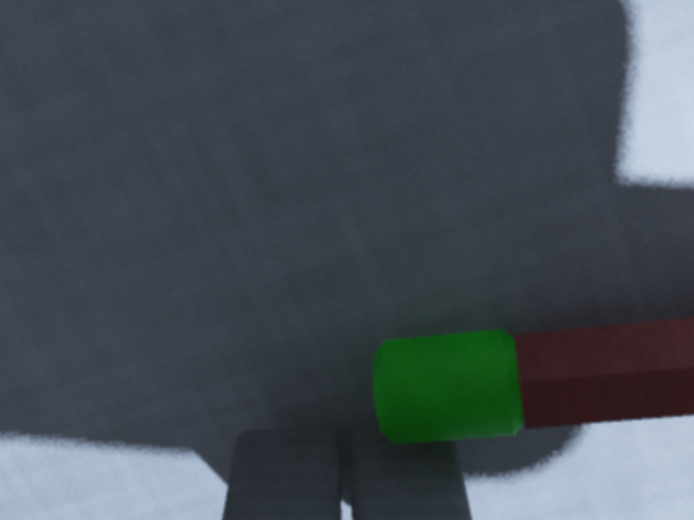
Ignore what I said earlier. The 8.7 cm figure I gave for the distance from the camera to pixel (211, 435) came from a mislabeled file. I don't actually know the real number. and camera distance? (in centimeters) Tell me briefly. 10.1 cm.
